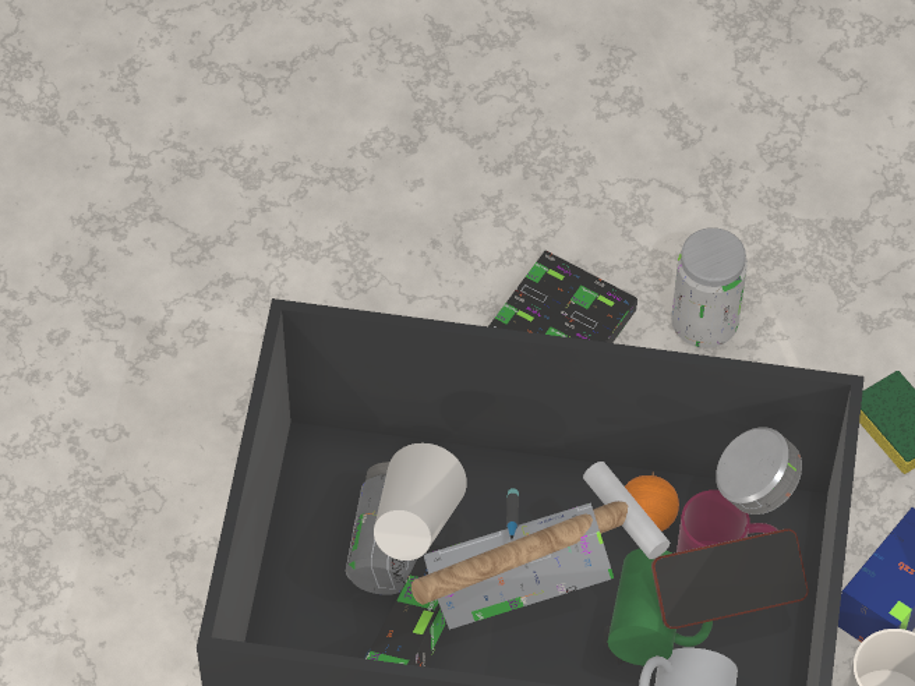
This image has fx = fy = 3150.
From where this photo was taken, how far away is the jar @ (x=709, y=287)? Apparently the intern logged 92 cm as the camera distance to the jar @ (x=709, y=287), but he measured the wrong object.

The camera is separated from the jar @ (x=709, y=287) by 332 cm.

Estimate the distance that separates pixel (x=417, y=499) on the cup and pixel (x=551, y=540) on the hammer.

The segment joining pixel (x=417, y=499) on the cup and pixel (x=551, y=540) on the hammer has a length of 14 cm.

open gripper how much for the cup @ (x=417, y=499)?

The cup @ (x=417, y=499) measures 7 cm across.

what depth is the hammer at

Measured from the camera, the hammer is 306 cm away.

